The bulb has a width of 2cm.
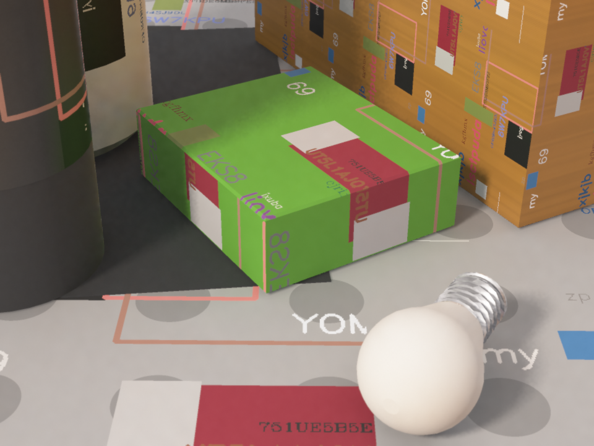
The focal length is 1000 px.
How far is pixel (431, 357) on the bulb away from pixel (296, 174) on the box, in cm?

6.7

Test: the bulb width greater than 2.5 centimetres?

nope

